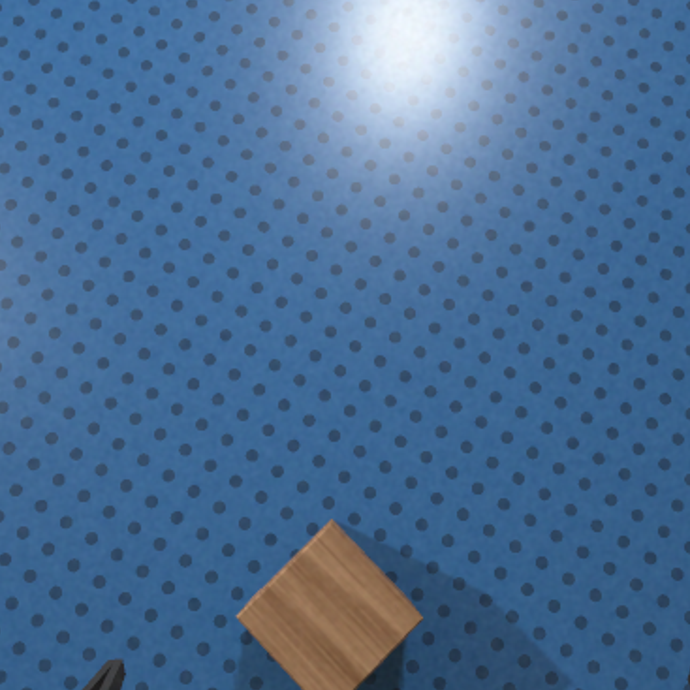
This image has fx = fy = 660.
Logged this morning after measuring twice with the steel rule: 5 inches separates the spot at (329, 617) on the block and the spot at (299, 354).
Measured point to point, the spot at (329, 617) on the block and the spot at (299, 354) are 5 inches apart.
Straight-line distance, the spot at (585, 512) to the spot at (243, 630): 7 inches.
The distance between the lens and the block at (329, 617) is 10 inches.
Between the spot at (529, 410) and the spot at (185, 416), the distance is 7 inches.
